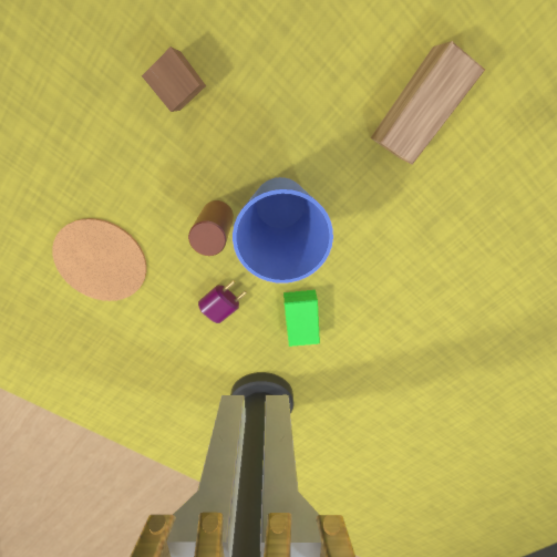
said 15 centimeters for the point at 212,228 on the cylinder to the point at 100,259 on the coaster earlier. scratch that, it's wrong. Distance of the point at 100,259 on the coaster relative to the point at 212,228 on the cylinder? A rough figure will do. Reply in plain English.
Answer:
Straight-line distance, the point at 212,228 on the cylinder to the point at 100,259 on the coaster: 17 centimeters.
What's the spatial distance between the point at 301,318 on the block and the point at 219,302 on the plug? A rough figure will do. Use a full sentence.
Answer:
From the point at 301,318 on the block to the point at 219,302 on the plug it is 10 centimeters.
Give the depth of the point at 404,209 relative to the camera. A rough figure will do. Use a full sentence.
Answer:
Along the camera's viewing axis, the point at 404,209 is 36 centimeters out.
